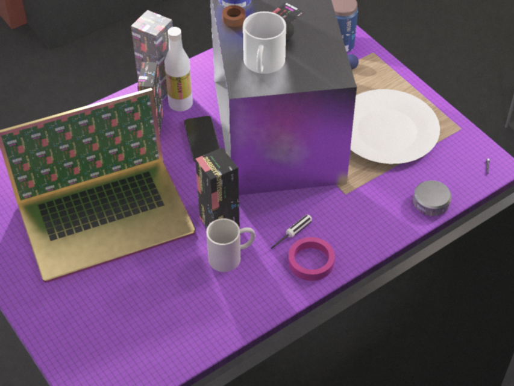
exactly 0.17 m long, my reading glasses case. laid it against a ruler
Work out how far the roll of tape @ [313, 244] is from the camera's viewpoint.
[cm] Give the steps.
Actual size ≈ 9.8 cm
Edges: (288, 259), (334, 259)
Size in the image = 334 − 288 = 46 px
Focal length ≈ 970 px
Depth = focal length × actual size ÷ size in the image = 970 × 9.8 ÷ 46 = 206.7 cm
